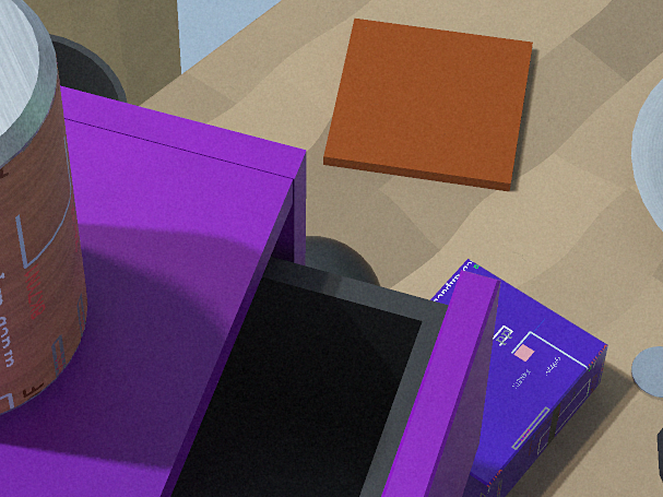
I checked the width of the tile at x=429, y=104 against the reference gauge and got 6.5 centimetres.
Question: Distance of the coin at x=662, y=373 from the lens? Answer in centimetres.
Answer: The depth is 72.1 centimetres.

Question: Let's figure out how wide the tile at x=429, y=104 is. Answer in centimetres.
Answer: 6.5 centimetres

